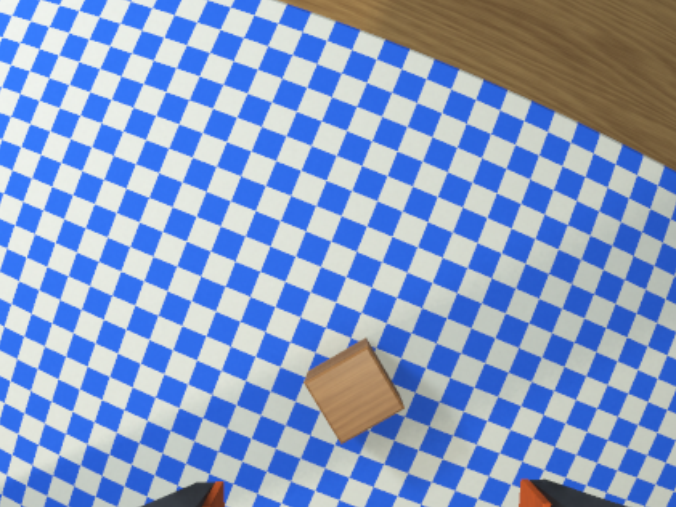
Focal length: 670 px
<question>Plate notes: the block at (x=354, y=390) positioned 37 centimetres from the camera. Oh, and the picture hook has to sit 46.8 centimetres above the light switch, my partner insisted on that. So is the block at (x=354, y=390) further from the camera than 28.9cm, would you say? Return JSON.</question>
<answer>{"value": true}</answer>
